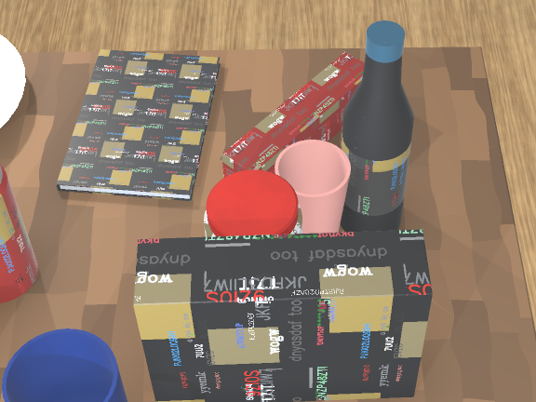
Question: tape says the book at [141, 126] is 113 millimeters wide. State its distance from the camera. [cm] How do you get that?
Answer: Physical size ~ 11.3 cm (your figure)
Endpoints: (80, 111), (204, 138)
Apparent size = sqrt((204 - 80)**2 + (138 - 111)**2) = 127 px
Focal length ~ 1020 px
Depth = focal length * physical size / apparent size = 1020 * 11.3 / 127 = 90.8 cm
